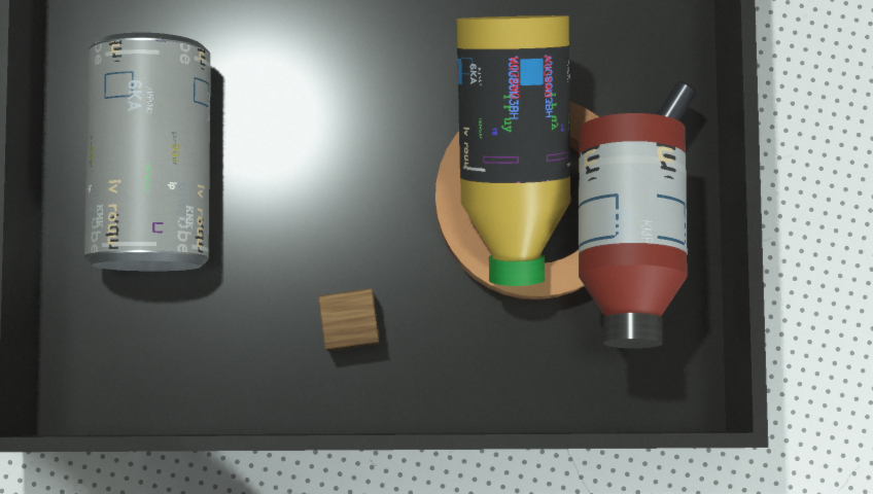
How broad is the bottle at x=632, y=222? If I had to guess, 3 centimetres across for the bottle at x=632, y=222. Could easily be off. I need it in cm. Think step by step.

Distance ≈ 76.4 cm
Edge pixels: (579, 231), (686, 231)
Size in pixels = 686 - 579 = 107 px
Focal length ≈ 1500 px
Actual size = distance × size in pixels / focal length = 76.4 × 107 / 1500 = 5.4 cm
